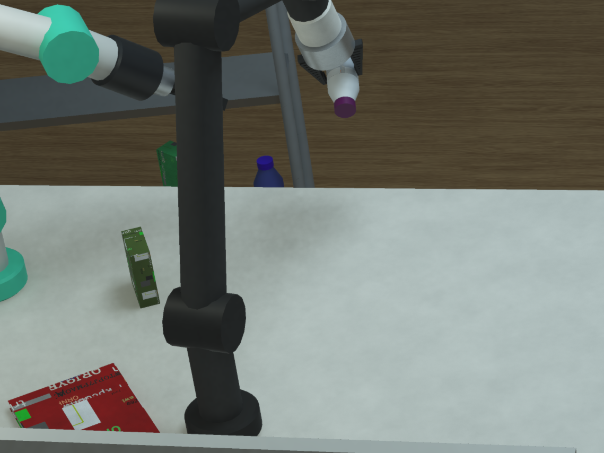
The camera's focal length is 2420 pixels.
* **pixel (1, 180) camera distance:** 5.38 meters
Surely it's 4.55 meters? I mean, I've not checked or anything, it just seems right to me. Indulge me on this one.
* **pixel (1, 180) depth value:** 5.38 meters
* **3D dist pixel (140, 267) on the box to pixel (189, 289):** 0.37 meters
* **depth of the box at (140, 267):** 3.36 meters
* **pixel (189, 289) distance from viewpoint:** 3.01 meters
